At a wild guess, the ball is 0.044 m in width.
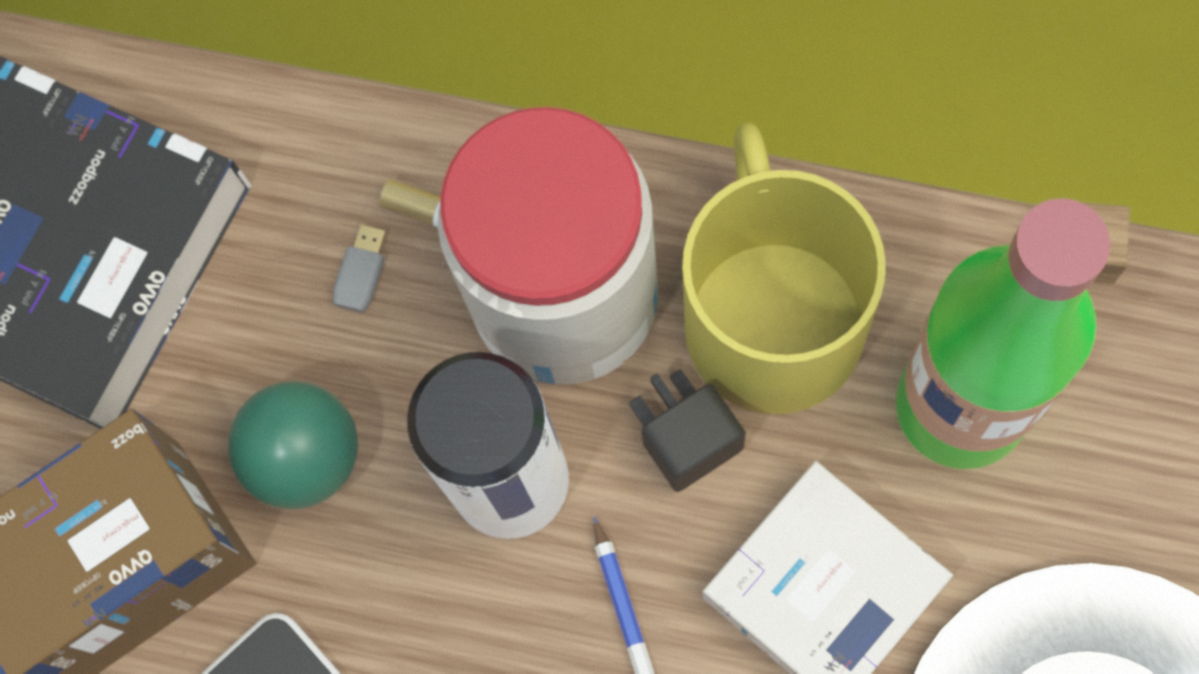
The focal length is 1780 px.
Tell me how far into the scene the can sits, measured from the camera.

Roughly 0.671 m.

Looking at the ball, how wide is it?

I'd estimate 0.055 m.

